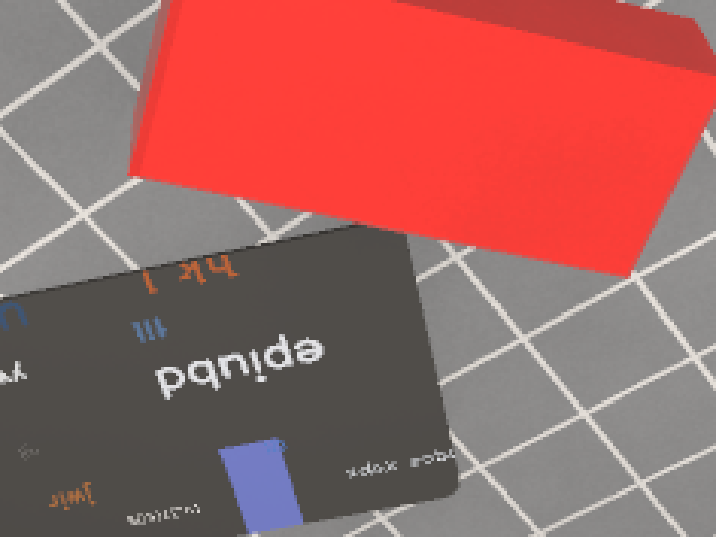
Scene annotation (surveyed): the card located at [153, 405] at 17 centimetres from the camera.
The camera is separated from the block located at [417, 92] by 13 centimetres.
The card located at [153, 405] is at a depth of 17 centimetres.
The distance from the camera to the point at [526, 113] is 13 centimetres.
